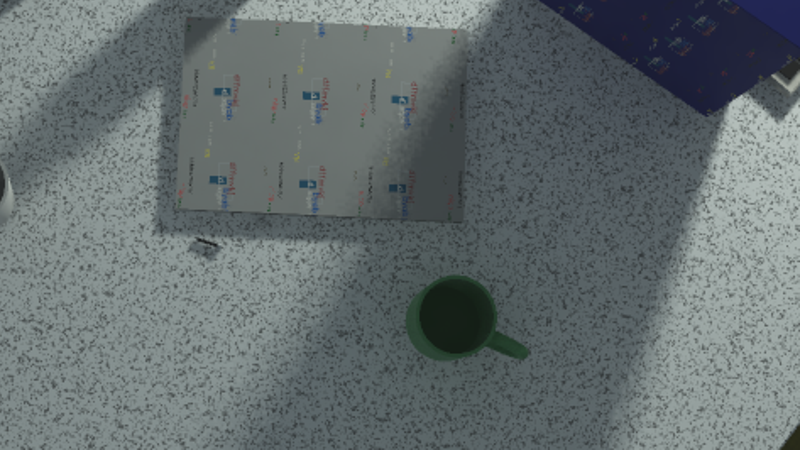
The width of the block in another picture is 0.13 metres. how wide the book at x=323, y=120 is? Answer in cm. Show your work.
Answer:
Distance ≈ 154.3 cm
Opposite edges: (319, 215), (328, 24)
Size in the image = √((328 - 319)² + (215 - 24)²) = 191 px
Focal length ≈ 1780 px
Physical size = distance × size in the image / focal length = 154.3 × 191 / 1780 = 16.6 cm
